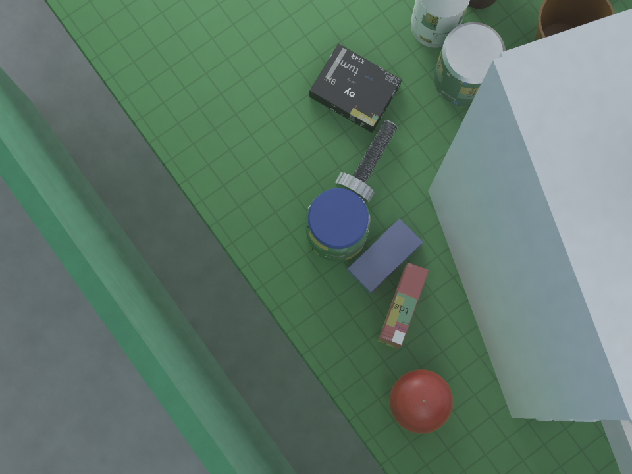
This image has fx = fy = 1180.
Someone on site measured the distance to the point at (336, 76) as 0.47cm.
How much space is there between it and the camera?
That 0.47cm doesn't fit this picture. I'd estimate 144.2cm.
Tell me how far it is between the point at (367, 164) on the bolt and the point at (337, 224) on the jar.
12.2cm
